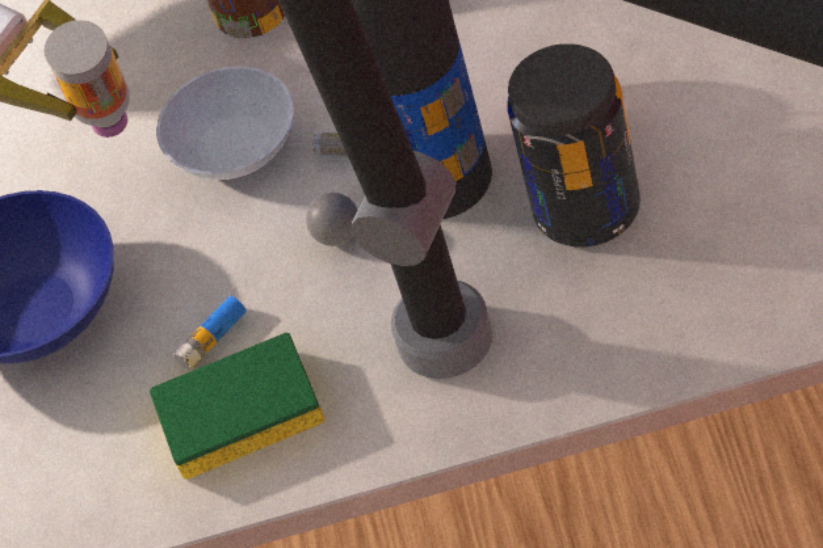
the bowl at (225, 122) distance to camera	6.2 ft
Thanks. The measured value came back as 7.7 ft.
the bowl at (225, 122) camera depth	7.7 ft
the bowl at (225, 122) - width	0.4 ft
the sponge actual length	0.5 ft
